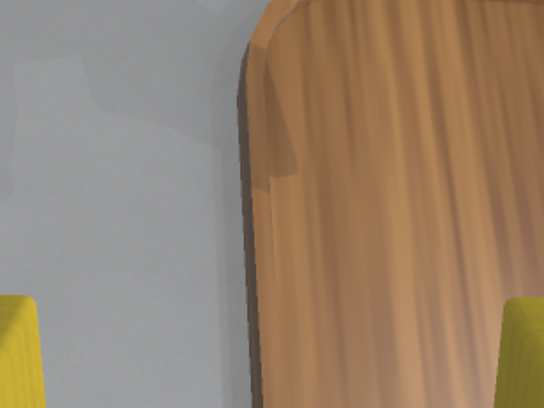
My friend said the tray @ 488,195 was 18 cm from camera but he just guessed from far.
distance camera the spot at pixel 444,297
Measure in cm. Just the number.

19.3

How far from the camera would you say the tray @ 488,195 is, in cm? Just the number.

20.3

